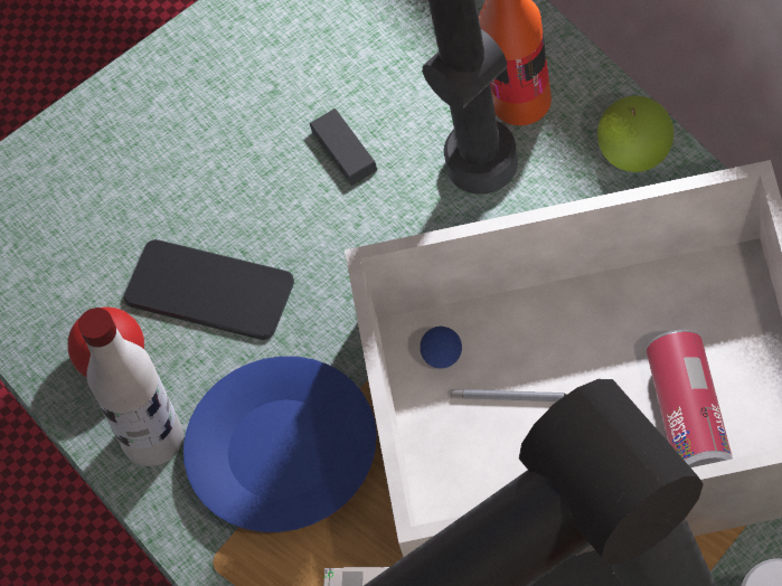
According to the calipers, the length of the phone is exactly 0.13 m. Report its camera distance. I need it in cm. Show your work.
True size = 13.0 cm (from the question)
Endpoints: (135, 270), (283, 307)
Size in the image = sqrt((283 - 135)**2 + (307 - 270)**2) = 153 px
Focal length ~ 2510 px
Depth = focal length * true size / size in the image = 2510 * 13.0 / 153 = 213.3 cm
